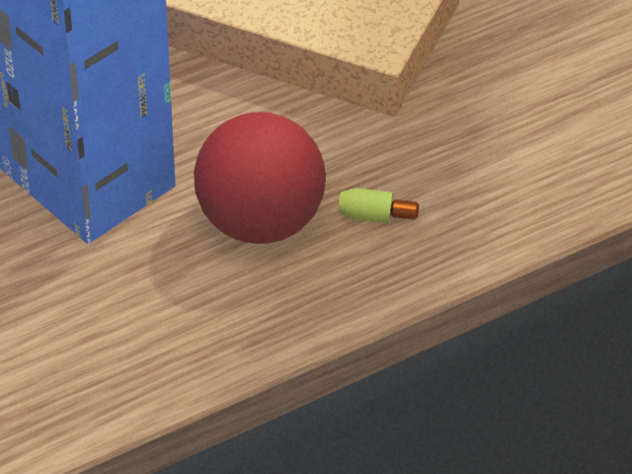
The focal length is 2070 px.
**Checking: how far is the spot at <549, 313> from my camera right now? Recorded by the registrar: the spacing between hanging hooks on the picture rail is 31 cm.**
221.8 cm.

